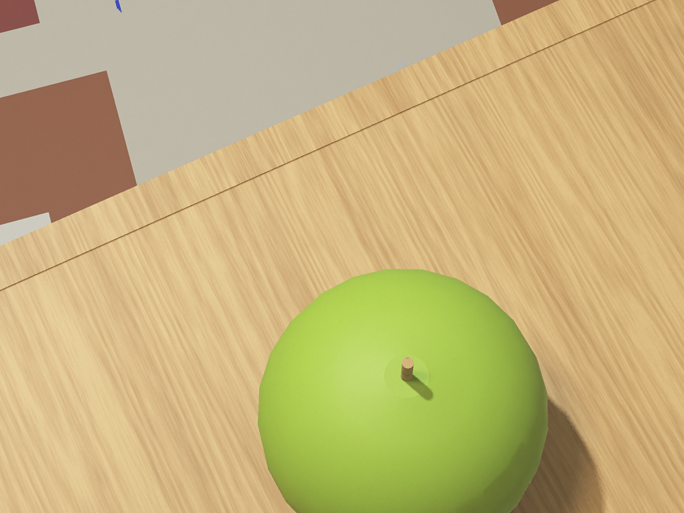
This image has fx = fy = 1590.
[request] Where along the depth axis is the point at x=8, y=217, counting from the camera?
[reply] Maybe 933 millimeters.
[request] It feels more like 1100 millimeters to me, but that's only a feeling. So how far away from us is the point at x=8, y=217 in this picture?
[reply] Around 933 millimeters.
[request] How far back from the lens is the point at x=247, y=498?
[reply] 400 millimeters, roughly.
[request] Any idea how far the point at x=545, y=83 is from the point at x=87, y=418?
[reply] 154 millimeters or so.
